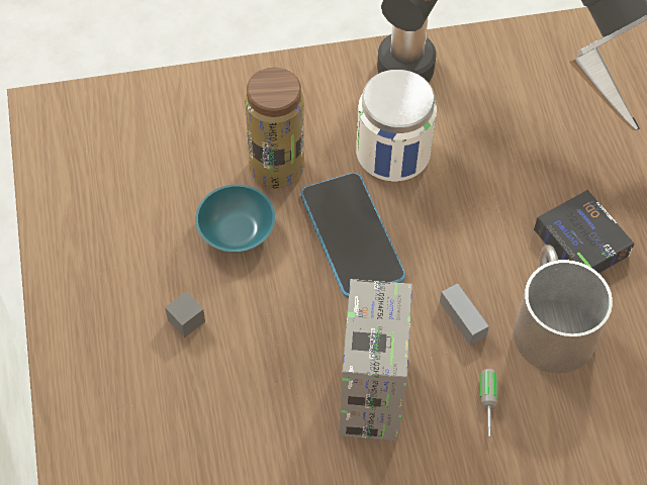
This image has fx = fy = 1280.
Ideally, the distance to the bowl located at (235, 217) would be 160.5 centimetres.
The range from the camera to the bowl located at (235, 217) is 144.3 centimetres.
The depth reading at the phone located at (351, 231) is 143 centimetres.
